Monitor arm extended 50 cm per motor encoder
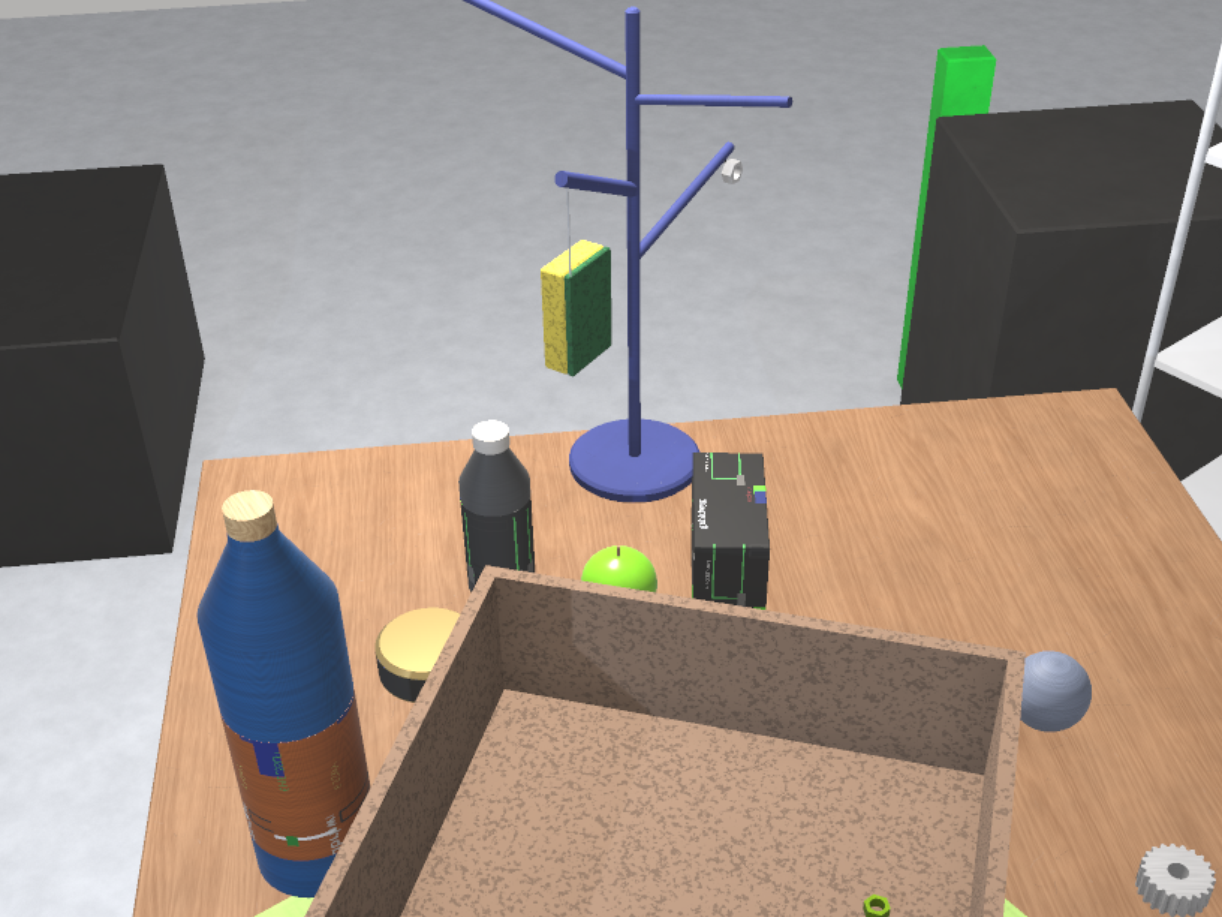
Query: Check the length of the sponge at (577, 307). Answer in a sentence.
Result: My estimate is 10.6 cm.
